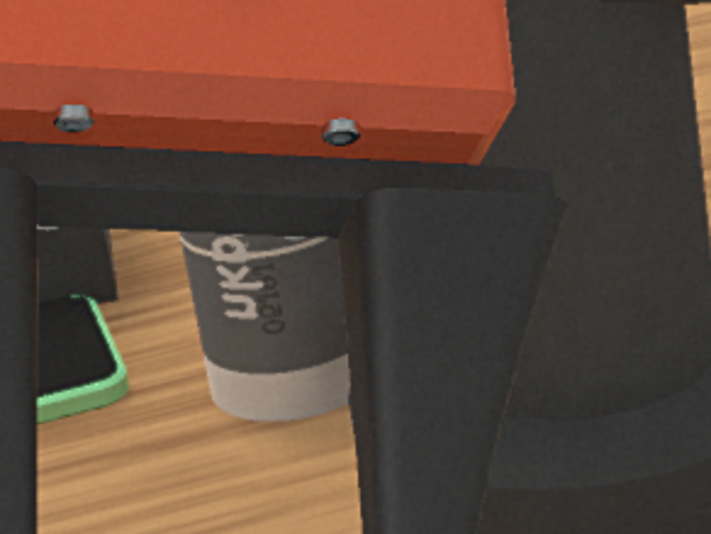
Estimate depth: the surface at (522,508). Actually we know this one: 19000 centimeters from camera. I think there's been a mix-up: it looks like 60.9 centimeters, not 19000 centimeters.
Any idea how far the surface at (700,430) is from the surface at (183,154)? 30.6 centimeters
